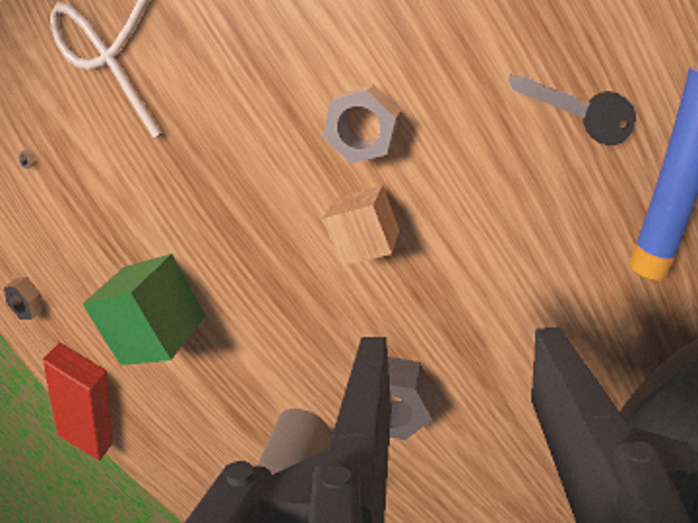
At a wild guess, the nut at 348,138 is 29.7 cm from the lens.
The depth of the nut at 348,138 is 19.4 cm.
